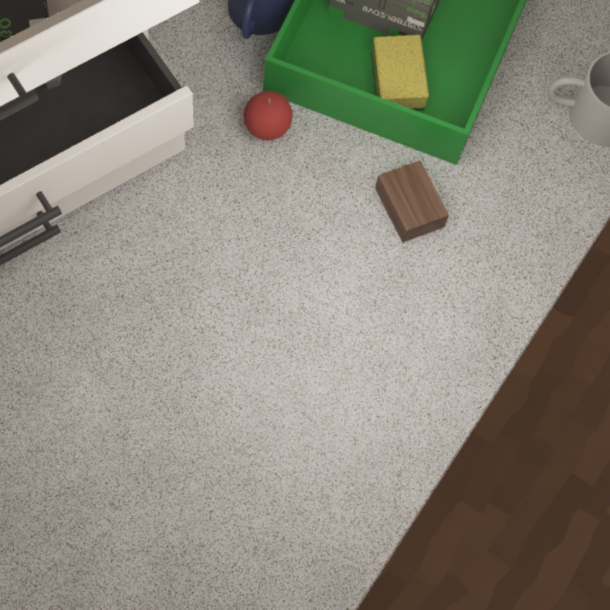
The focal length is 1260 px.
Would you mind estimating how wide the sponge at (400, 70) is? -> 0.065 metres.
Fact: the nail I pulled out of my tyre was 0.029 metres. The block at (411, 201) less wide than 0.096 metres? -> Yep.
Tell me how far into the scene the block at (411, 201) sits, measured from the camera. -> 1.503 metres.
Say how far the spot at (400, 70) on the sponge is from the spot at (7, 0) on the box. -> 0.573 metres.
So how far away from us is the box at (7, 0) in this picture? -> 1.199 metres.
